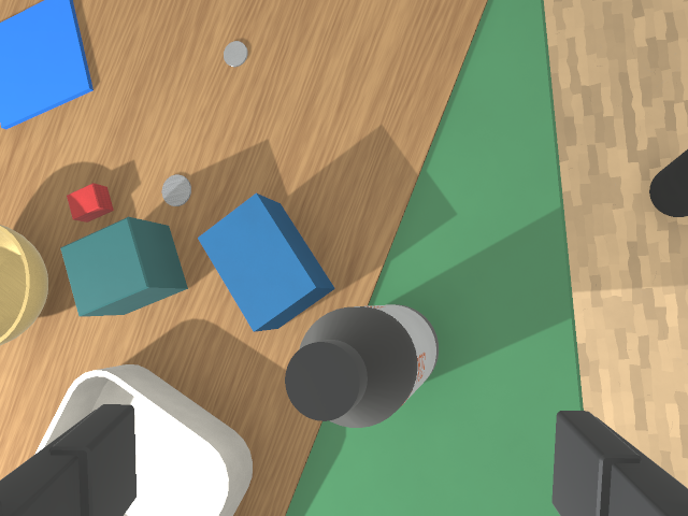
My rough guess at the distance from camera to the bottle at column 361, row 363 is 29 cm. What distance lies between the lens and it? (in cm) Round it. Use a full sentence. The camera is separated from the bottle at column 361, row 363 by 22 cm.
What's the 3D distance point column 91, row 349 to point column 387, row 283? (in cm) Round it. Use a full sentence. Measured point to point, point column 91, row 349 and point column 387, row 283 are 23 cm apart.
